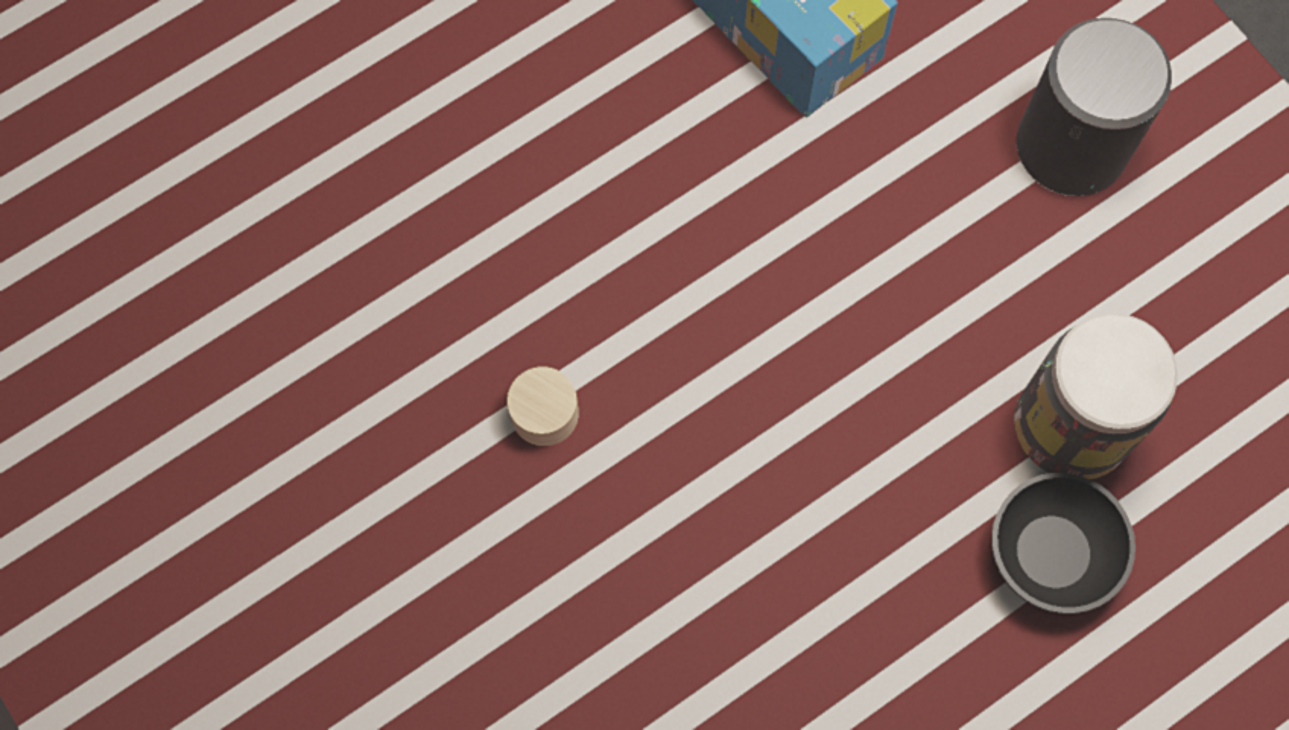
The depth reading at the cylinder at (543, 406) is 109 cm.
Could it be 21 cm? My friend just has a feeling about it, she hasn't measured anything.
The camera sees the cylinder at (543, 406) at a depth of 109 cm.
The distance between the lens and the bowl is 108 cm.
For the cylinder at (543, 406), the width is 4 cm.
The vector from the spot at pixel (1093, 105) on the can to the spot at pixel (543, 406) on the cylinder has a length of 38 cm.
